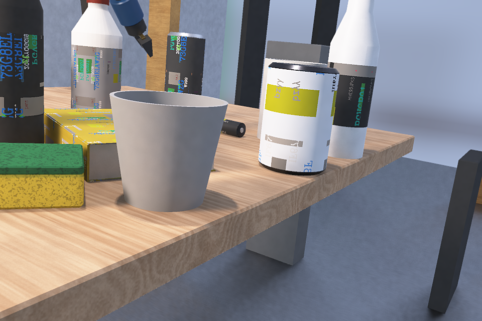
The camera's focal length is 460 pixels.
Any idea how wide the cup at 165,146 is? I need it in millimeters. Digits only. 71
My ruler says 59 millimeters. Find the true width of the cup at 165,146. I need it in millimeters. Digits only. 59
